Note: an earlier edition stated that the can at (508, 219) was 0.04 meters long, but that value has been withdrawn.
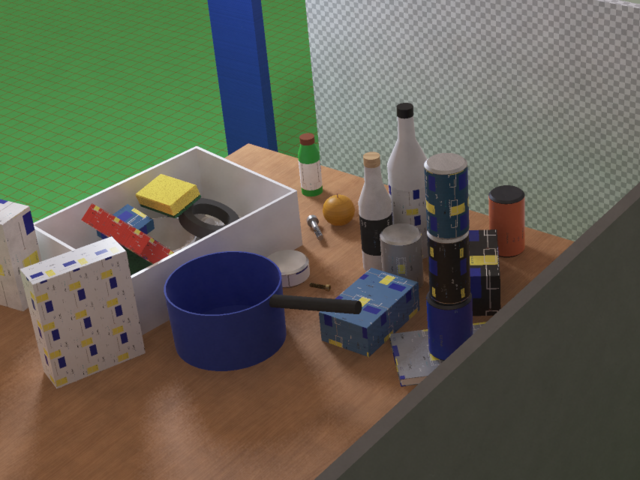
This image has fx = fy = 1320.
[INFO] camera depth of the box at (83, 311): 2.16 meters.
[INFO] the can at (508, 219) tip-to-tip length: 0.13 meters.
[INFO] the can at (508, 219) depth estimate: 2.4 meters.
